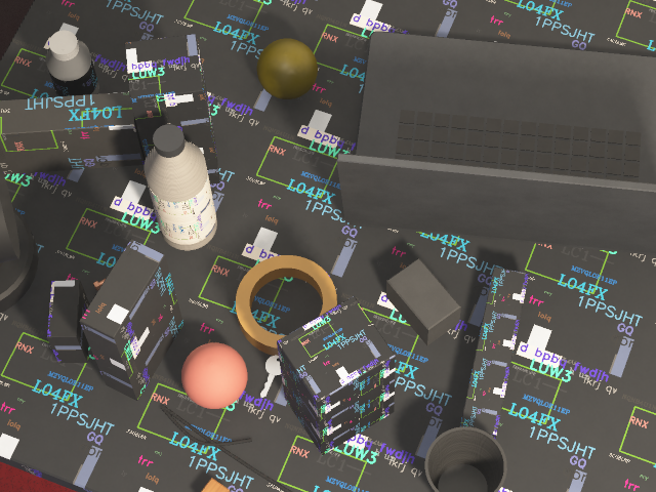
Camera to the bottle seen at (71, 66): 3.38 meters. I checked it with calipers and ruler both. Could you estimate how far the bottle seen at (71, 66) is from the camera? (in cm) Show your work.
Depth = 338.0 cm (as stated)
There's nothing to calculate: the depth is 338.0 cm.
